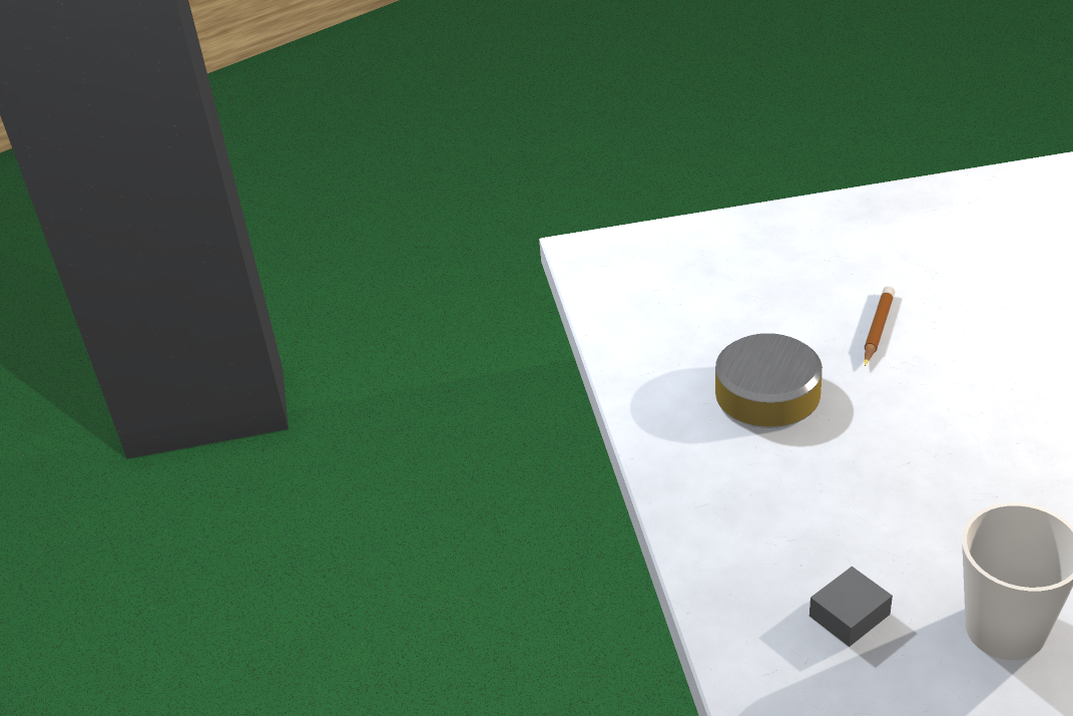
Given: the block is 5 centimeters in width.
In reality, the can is 9 centimeters wide.
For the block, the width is 5 centimeters.
